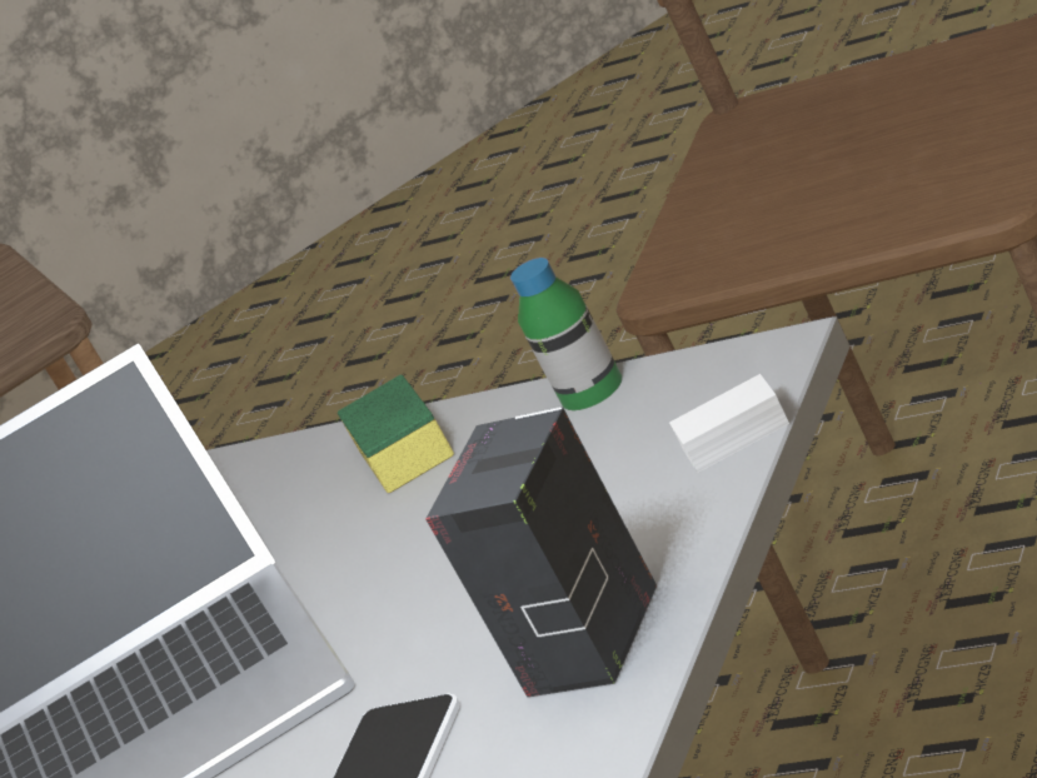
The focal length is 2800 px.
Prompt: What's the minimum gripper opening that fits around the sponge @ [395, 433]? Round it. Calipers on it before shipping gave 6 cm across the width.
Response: 6 cm

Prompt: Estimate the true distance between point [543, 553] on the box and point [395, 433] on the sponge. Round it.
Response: 40 cm

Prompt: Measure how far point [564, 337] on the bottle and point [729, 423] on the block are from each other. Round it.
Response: 18 cm

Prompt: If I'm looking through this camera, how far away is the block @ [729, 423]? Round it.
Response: 194 cm

